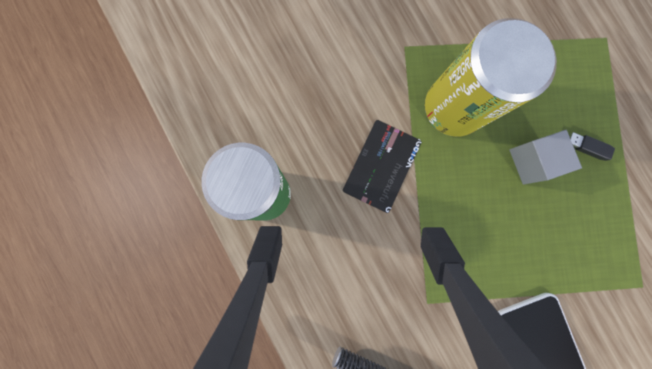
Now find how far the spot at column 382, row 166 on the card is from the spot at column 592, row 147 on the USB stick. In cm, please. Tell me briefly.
Roughly 22.2cm in a straight line.

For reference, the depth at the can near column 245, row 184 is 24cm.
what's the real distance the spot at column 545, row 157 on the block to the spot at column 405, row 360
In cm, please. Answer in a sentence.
It comes to 23.5cm.

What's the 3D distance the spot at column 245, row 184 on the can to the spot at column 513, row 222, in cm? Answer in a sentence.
I get 28.4cm.

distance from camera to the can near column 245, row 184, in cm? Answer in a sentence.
The depth is 24cm.

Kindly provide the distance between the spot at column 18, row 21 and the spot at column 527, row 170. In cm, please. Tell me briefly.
Straight line: 133.2cm.

